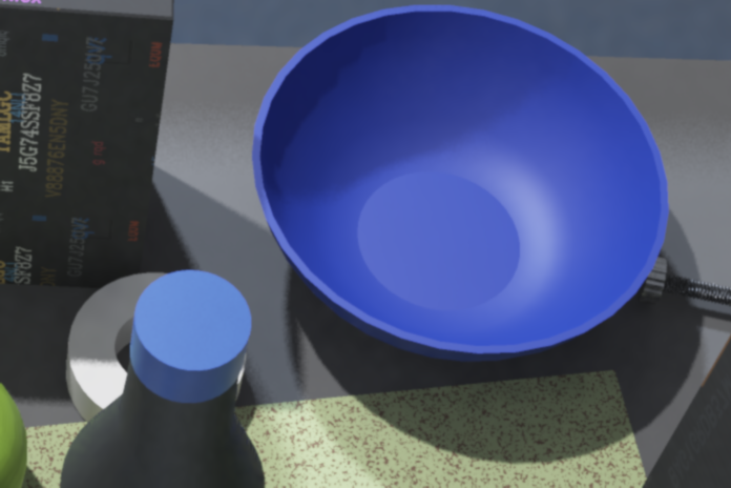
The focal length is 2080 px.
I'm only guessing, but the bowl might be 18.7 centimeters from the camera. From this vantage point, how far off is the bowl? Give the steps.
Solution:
True span ~ 16.2 cm
Edges: (264, 100), (652, 267)
Span in the image = sqrt((652 - 264)**2 + (267 - 100)**2) = 422 px
Distance from the camera = focal length * true span / span in the image = 2080 * 16.2 / 422 = 79.8 cm
